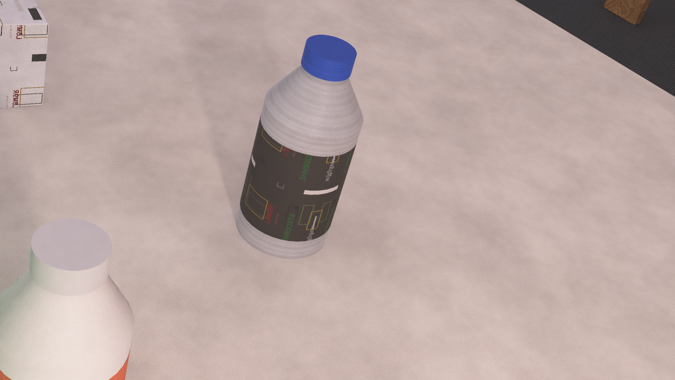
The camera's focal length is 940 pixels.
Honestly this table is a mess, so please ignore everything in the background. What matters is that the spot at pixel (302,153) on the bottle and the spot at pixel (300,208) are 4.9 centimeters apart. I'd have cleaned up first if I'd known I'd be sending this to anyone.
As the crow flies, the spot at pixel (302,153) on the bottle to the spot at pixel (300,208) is 4.9 centimeters.
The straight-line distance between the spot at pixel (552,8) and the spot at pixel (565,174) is 296.4 centimeters.
